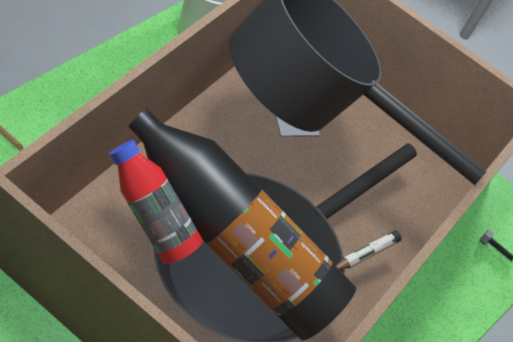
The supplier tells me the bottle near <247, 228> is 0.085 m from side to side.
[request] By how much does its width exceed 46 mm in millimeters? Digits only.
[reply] 39
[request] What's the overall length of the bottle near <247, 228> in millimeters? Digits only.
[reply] 313
